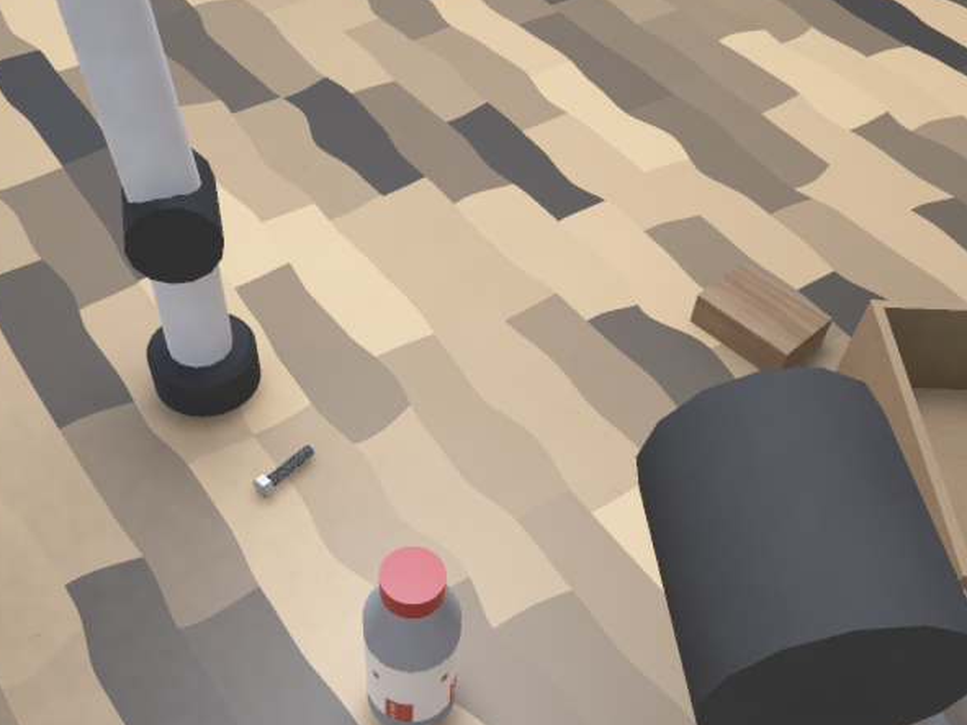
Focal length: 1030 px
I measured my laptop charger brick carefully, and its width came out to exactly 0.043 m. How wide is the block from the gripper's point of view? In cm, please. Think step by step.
Depth ≈ 70.4 cm
Endpoints: (708, 287), (810, 353)
Apparent size = √((810 - 708)² + (353 - 287)²) = 121 px
Real size = depth · apparent size / focal length = 70.4 · 121 / 1030 = 8.3 cm
